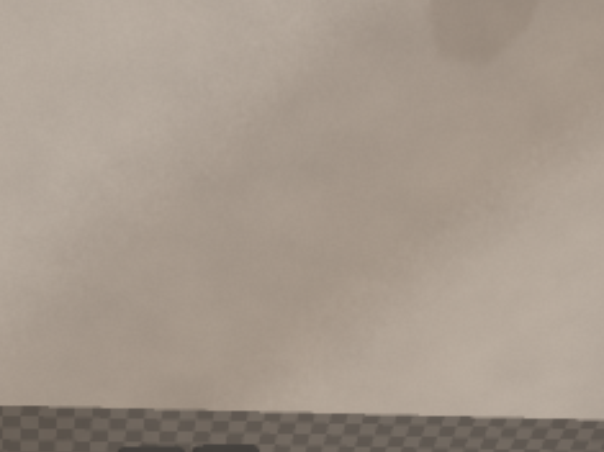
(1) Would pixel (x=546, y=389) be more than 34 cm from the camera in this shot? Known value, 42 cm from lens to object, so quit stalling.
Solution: yep
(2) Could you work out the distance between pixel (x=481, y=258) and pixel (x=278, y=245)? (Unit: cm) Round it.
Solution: around 7 cm
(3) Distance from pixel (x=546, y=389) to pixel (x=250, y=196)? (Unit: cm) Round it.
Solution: around 15 cm
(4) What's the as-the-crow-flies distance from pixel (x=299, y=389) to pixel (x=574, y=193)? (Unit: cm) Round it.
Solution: around 12 cm
